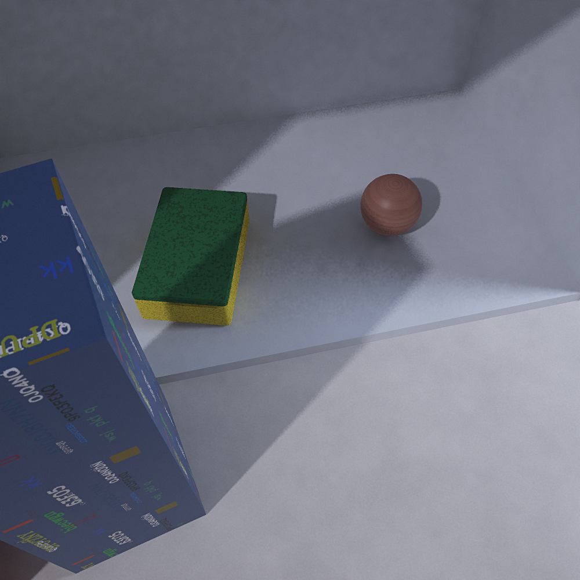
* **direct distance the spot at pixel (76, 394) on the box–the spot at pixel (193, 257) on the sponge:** 208 millimeters.
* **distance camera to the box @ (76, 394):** 163 millimeters.
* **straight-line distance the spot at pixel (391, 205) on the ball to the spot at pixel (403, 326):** 81 millimeters.
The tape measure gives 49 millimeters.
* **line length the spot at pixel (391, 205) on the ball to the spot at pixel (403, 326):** 49 millimeters.
